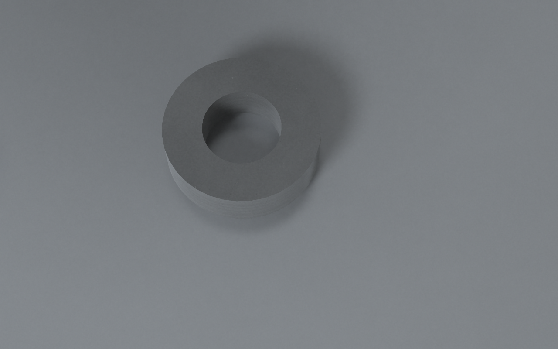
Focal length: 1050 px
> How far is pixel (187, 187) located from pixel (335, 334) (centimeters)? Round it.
Approximately 8 cm.
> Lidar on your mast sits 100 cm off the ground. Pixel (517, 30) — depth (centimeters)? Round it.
That's 46 cm.
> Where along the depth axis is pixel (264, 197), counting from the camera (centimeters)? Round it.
Its depth is about 41 cm.
